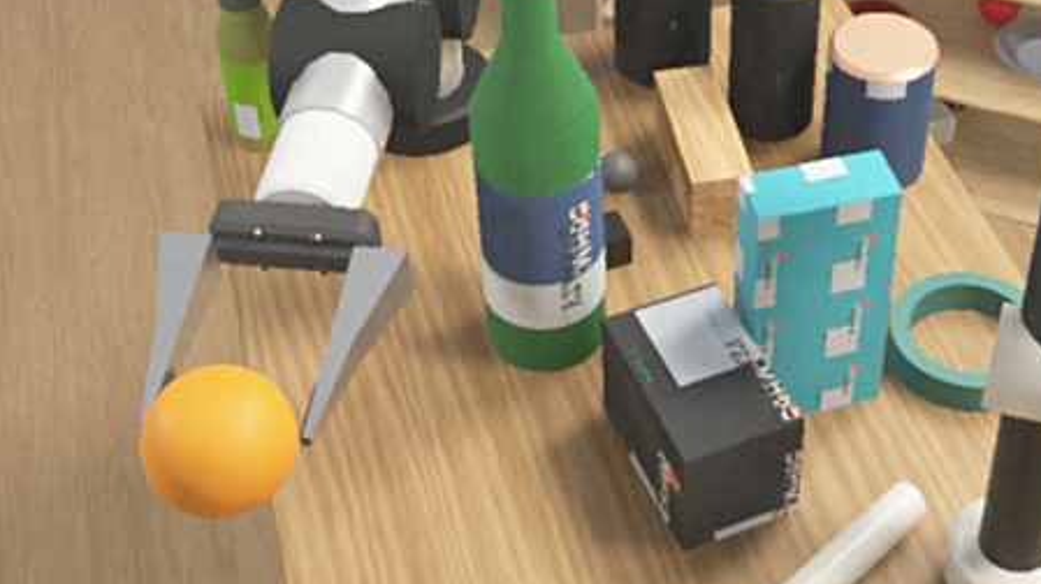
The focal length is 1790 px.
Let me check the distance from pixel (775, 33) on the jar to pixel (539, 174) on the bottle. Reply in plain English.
It's about 10.6 in.
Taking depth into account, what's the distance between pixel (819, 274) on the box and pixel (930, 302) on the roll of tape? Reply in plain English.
The distance is about 6.3 in.
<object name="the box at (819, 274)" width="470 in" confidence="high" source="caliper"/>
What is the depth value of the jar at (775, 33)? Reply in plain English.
Estimated at 48.3 in.
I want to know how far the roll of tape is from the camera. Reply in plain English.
45.6 in.
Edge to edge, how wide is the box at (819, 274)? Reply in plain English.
That 470 in doesn't fit this picture. I'd estimate 3.7 in.
